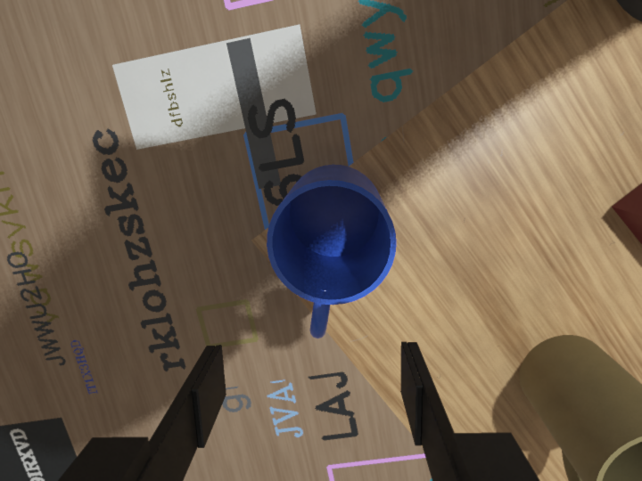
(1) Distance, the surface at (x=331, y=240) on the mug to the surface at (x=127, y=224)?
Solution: Roughly 150 mm
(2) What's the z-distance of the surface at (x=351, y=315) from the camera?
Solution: Roughly 331 mm
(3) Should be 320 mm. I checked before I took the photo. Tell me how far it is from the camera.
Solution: 320 mm
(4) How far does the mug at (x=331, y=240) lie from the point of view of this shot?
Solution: Roughly 302 mm
